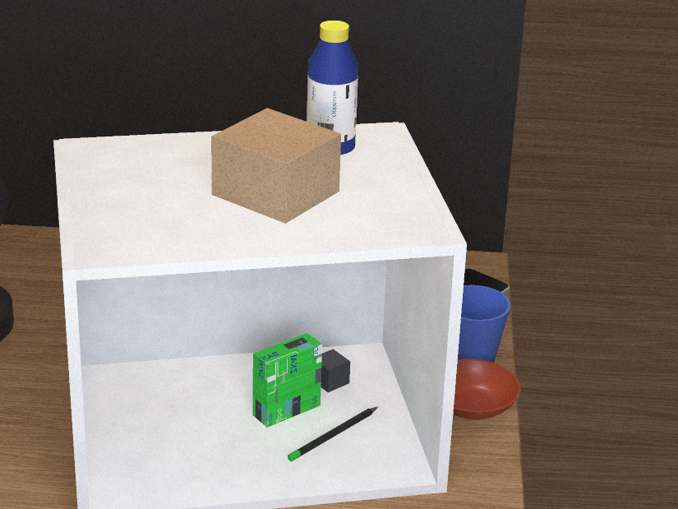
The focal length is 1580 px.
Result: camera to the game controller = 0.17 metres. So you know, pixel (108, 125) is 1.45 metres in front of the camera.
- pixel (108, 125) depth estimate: 1.45 metres.
